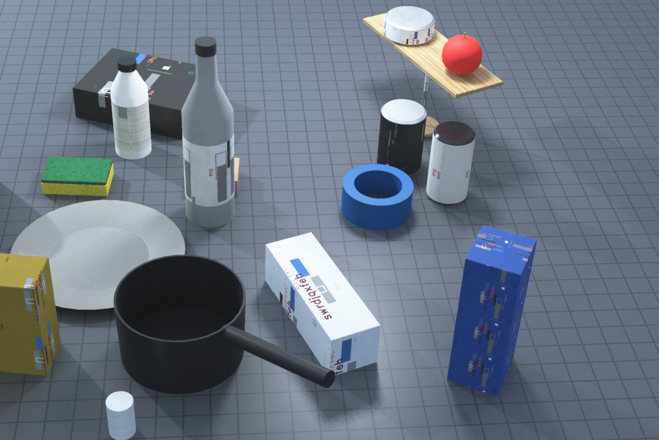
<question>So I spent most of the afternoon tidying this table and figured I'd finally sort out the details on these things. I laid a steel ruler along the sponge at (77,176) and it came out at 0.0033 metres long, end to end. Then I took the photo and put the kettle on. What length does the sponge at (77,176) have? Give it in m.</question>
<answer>That 0.0033 metres doesn't fit this picture. I'd estimate 0.11 metres.</answer>
